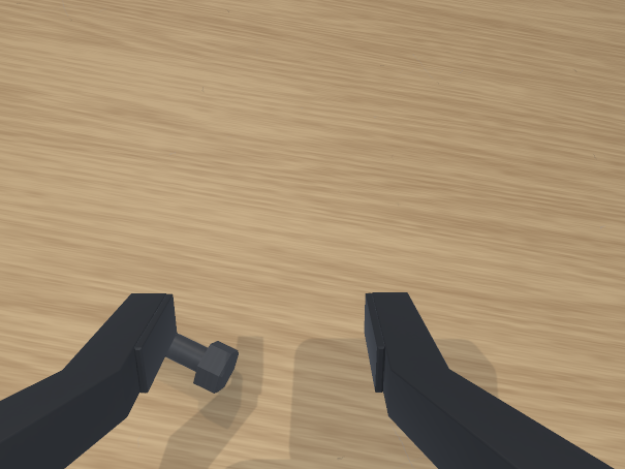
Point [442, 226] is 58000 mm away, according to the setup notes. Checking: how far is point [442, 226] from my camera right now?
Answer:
Roughly 291 mm. The 58000 mm figure must have the wrong number or unit.
